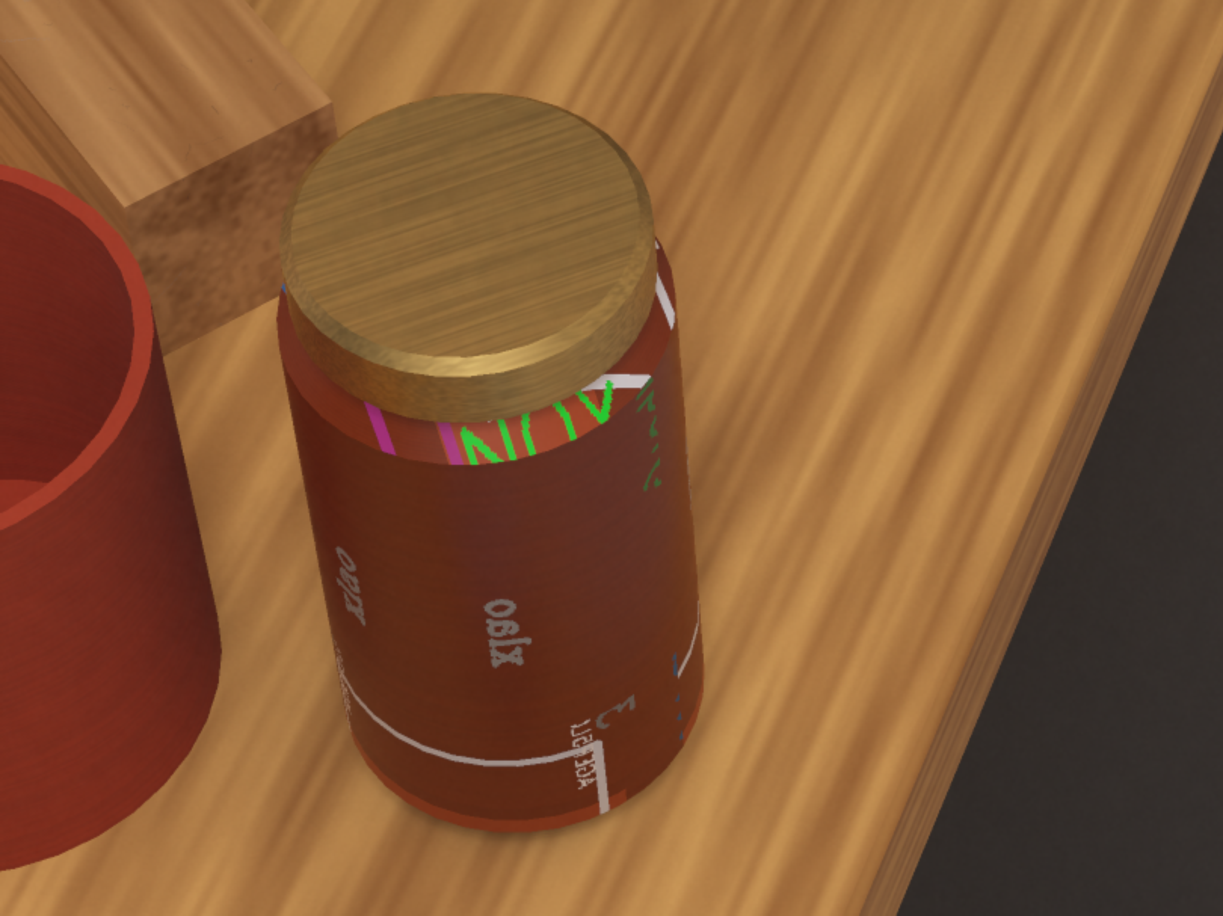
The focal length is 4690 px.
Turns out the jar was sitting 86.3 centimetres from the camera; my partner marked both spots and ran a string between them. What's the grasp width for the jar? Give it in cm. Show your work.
Distance = 86.3 cm (as stated)
Endpoints: (305, 494), (685, 431)
Size in the image = √((685 − 305)² + (494 − 431)²) = 385 px
Actual size = distance × size in the image ÷ focal length = 86.3 × 385 ÷ 4690 = 7.1 cm
